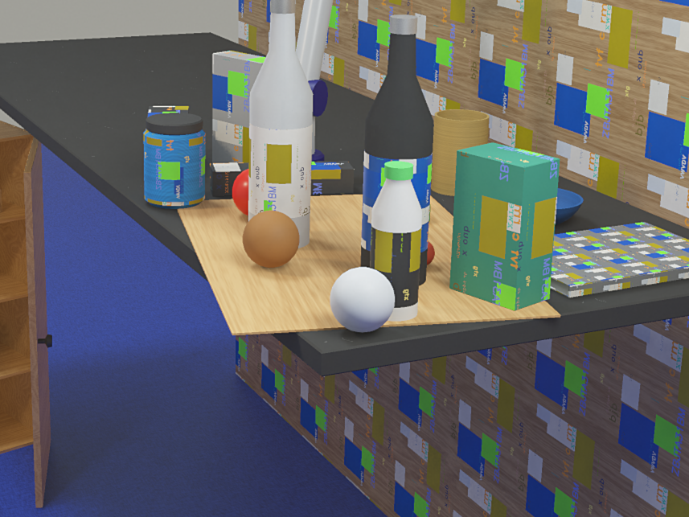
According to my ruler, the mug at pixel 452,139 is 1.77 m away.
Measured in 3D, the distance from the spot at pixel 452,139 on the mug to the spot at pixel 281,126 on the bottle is 0.33 m.
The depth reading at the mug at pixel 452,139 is 1.77 m.
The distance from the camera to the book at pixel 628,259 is 1.52 m.
